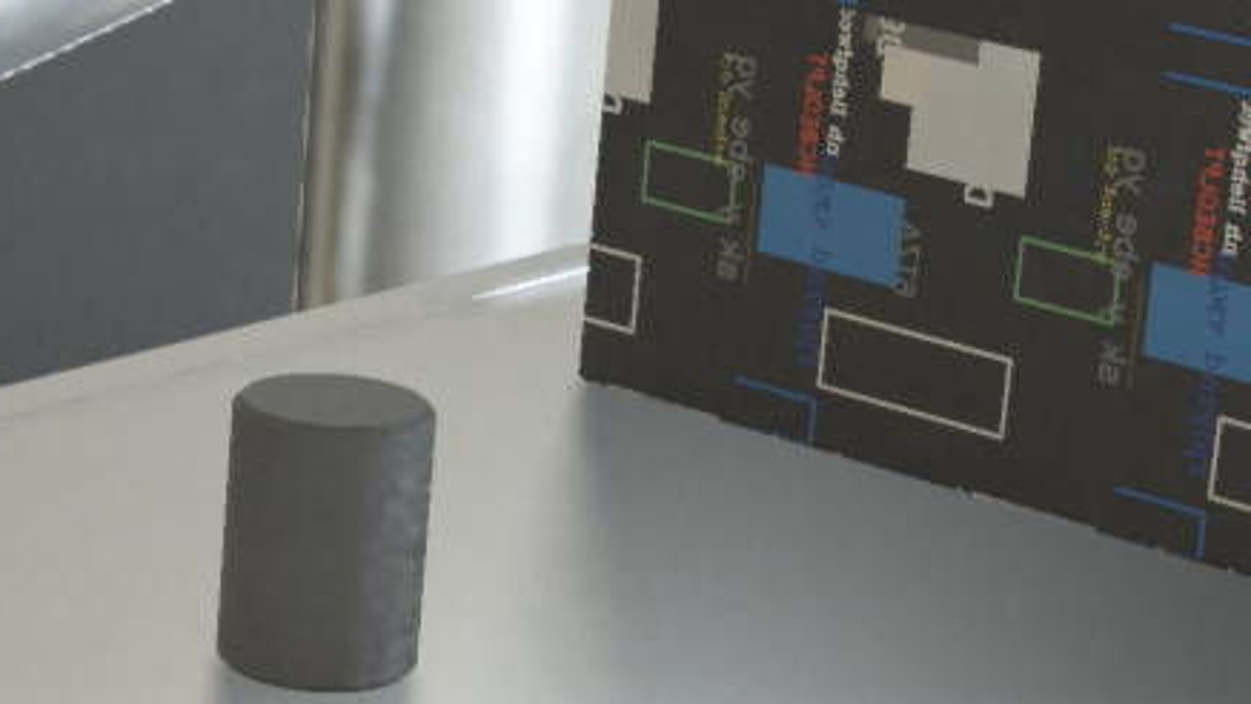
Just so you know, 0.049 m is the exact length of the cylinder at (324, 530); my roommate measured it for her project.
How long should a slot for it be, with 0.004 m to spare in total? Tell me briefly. That comes to 0.053 m.
